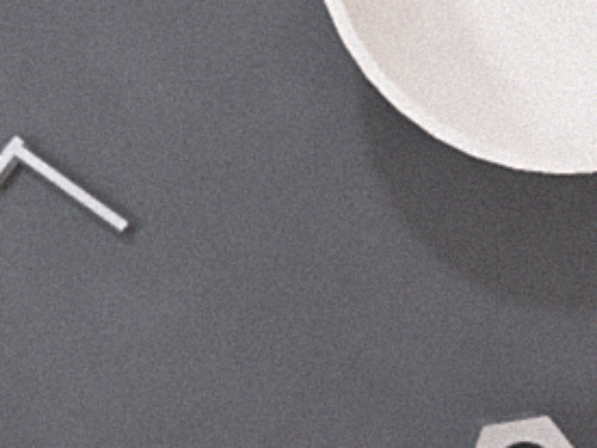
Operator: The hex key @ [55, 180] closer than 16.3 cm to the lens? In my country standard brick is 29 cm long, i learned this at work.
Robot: Nope.
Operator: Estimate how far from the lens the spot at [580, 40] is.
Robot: 22 cm.
